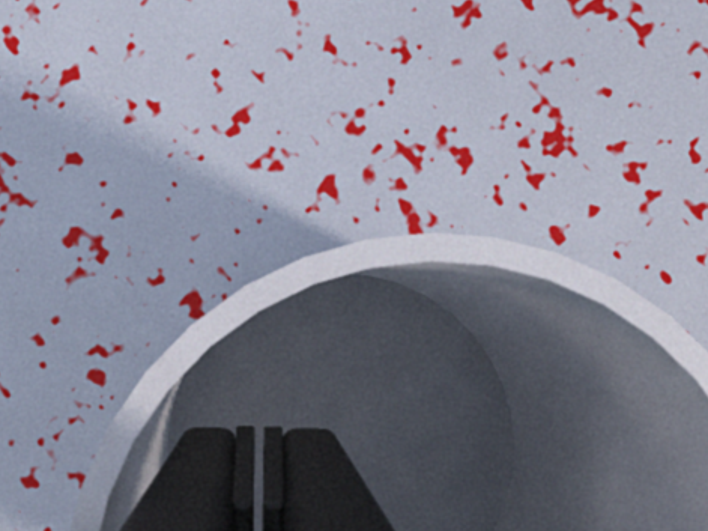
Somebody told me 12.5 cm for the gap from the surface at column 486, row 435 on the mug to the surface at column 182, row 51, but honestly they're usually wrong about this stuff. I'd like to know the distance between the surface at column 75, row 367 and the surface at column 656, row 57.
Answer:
14.3 cm
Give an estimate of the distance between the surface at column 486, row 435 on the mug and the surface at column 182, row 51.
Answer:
10.4 cm
